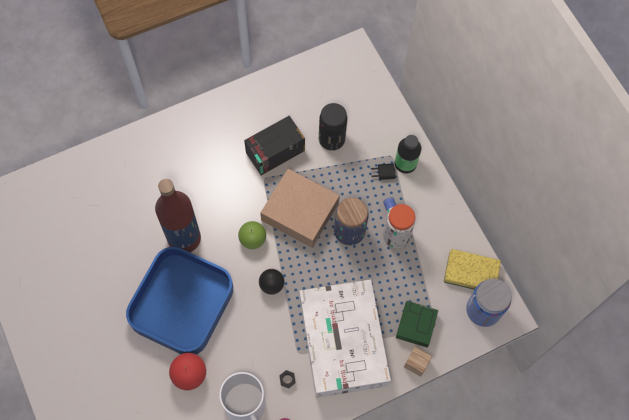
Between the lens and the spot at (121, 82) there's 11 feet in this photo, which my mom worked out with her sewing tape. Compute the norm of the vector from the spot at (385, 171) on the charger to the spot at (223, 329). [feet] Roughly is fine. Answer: 2 feet
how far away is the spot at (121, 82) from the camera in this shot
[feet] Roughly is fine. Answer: 11 feet
